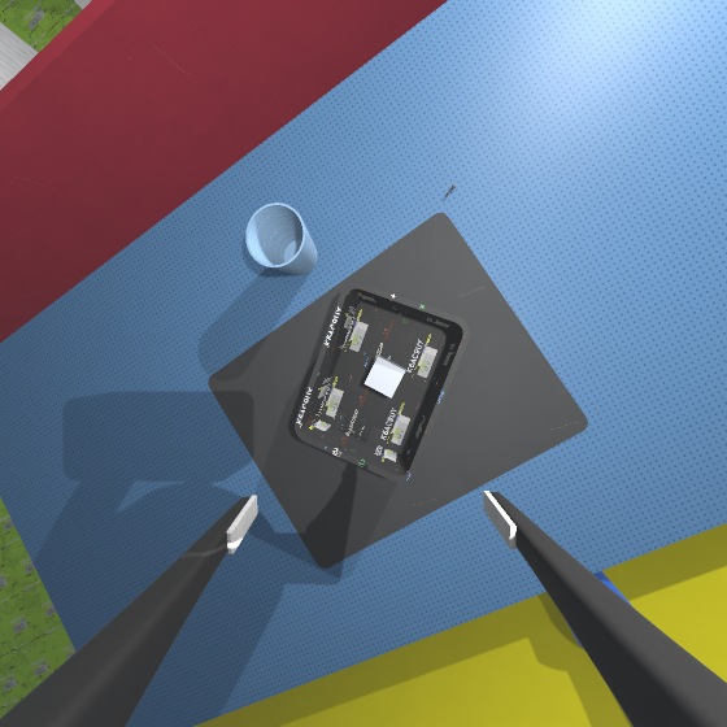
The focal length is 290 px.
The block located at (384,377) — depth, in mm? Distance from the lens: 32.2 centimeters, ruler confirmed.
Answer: The camera is 322 mm from the block located at (384,377).
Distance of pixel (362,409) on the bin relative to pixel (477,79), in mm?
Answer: Straight line: 401 mm.
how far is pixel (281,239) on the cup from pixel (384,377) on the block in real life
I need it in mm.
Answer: 209 mm
